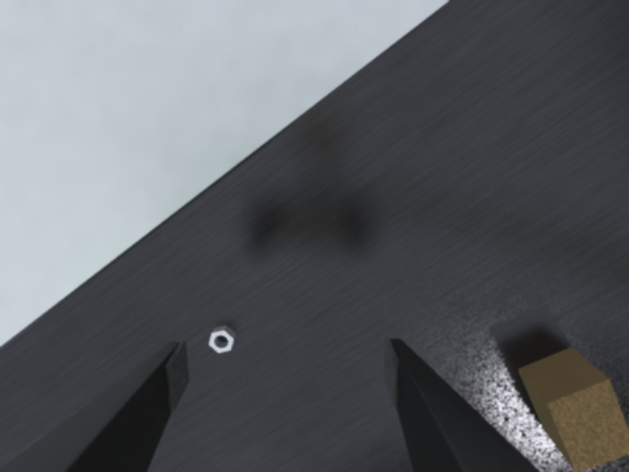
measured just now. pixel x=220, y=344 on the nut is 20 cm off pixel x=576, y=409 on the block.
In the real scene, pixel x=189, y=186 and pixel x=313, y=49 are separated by 51 cm, point to point.
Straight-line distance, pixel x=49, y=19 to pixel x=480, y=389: 131 cm.
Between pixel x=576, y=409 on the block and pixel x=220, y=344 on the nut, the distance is 20 cm.
